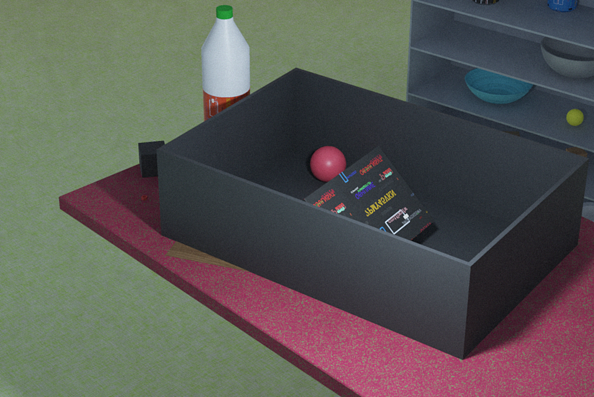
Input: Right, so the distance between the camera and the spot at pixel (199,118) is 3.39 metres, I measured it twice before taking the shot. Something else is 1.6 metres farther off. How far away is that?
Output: 4.99 metres
